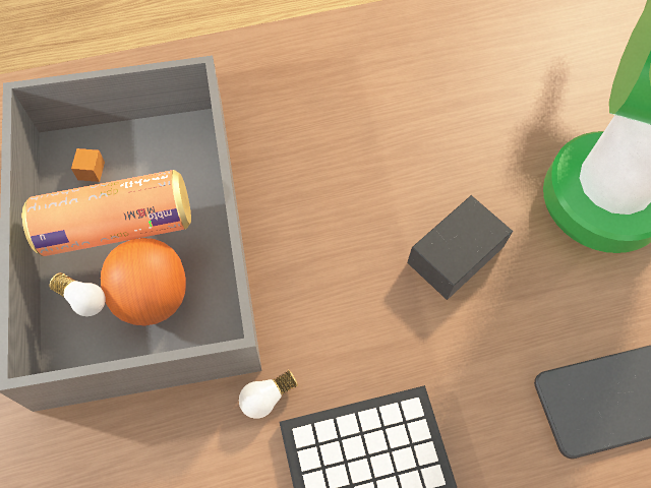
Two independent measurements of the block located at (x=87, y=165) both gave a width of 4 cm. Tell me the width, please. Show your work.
True size = 4.0 cm (from the question)
Answer: 4.0 cm
